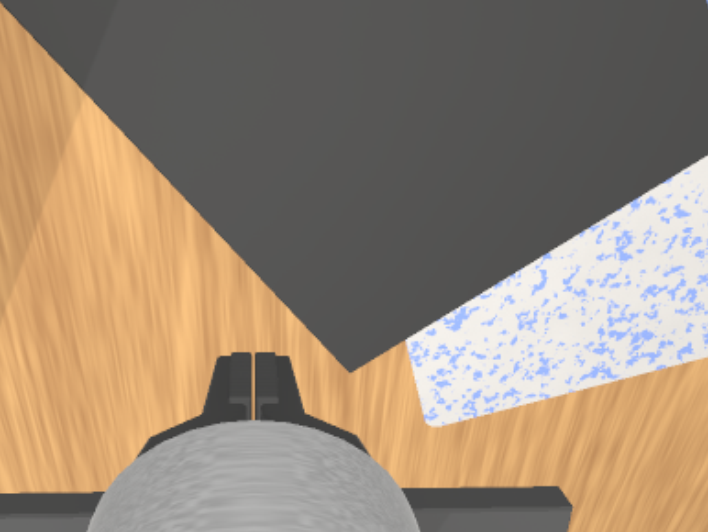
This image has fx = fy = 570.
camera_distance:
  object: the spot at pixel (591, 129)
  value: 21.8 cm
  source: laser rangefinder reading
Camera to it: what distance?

21.8 cm

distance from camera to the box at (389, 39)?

18.7 cm

